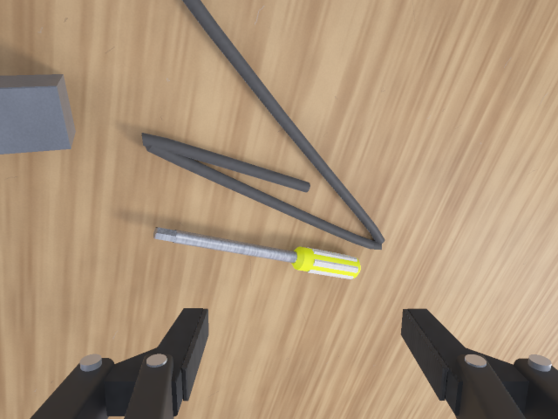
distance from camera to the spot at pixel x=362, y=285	28.5 cm.
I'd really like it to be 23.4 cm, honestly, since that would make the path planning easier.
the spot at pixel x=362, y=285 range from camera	28.5 cm.
